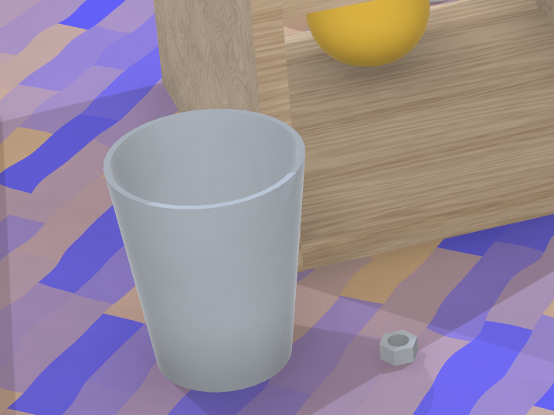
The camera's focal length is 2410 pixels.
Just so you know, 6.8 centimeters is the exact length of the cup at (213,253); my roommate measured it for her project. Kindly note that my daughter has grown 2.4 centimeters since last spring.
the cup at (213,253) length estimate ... 6.8 centimeters.
